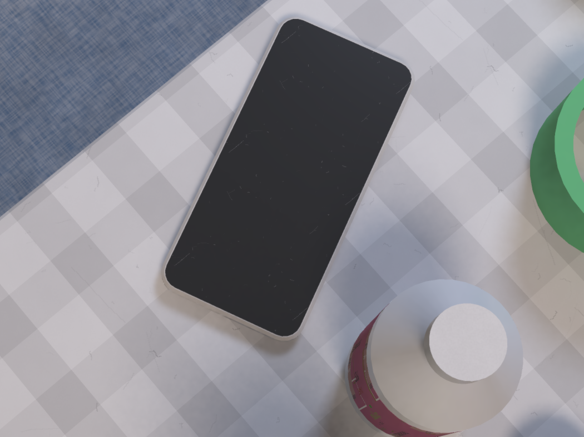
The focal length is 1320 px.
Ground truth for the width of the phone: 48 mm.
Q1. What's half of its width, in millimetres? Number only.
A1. 24

